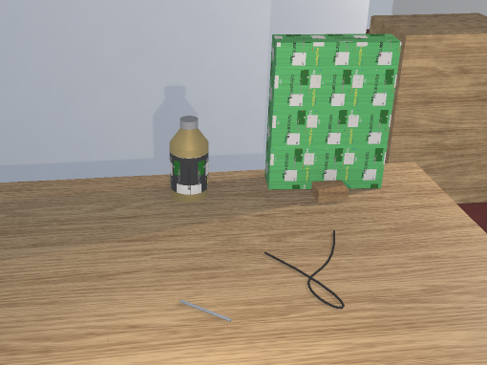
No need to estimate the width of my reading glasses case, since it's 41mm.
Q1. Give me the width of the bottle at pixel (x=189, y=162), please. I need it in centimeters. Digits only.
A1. 6.1

